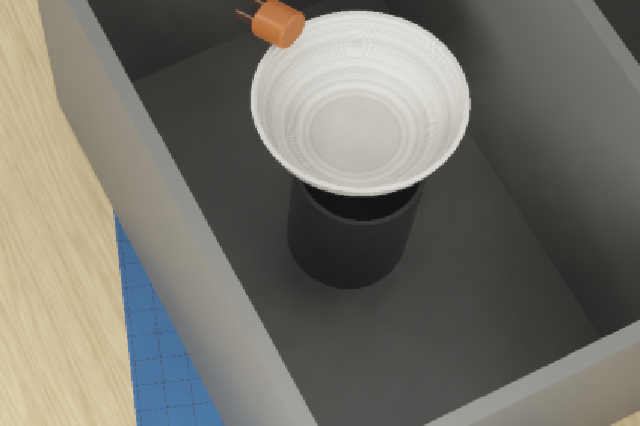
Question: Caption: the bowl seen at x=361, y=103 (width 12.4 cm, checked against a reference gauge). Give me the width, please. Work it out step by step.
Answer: Physical span ≈ 12.4 cm (your figure)
There's nothing to calculate: the width is 12.4 cm.
